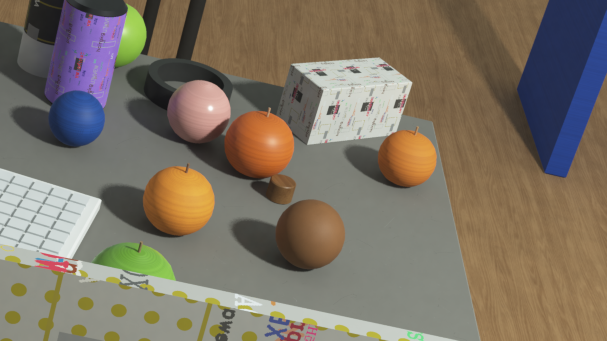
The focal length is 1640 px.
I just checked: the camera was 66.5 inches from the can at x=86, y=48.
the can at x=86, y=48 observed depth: 66.5 inches.
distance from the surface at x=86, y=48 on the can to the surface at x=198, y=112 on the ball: 5.2 inches.
